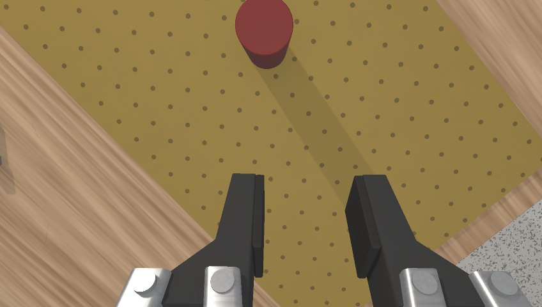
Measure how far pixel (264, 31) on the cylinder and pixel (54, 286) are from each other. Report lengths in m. 0.287 metres
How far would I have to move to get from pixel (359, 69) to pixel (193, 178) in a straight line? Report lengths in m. 0.159 metres
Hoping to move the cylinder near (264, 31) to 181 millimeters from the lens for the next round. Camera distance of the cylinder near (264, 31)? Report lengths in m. 0.167 metres
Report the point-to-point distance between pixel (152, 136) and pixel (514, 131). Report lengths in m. 0.291 metres
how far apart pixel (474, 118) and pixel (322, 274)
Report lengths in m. 0.179 metres
